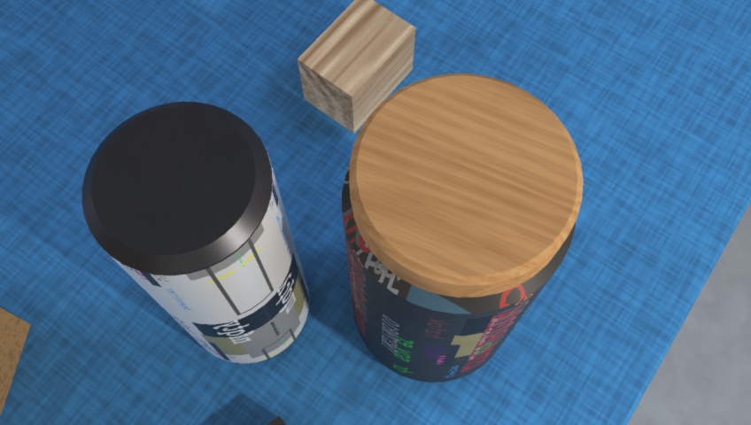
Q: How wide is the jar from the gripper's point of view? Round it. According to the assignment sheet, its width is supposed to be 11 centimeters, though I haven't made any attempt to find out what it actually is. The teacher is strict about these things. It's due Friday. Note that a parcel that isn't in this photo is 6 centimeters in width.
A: around 6 centimeters
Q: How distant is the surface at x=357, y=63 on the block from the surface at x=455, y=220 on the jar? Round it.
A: around 16 centimeters
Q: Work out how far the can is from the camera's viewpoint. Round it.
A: around 20 centimeters
